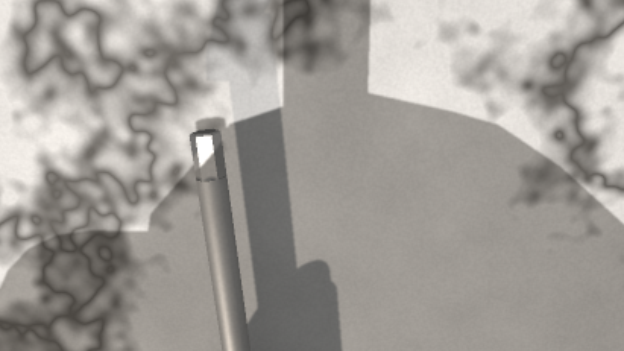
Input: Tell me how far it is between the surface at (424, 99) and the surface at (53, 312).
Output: Straight line: 10.4 centimeters.
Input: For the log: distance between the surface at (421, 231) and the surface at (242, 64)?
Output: My estimate is 5.8 centimeters.
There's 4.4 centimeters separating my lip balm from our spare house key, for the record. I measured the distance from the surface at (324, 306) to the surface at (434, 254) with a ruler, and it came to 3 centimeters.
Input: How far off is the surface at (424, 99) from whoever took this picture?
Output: That's 13.9 centimeters.
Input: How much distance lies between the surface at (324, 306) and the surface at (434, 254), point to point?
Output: I get 3 centimeters.
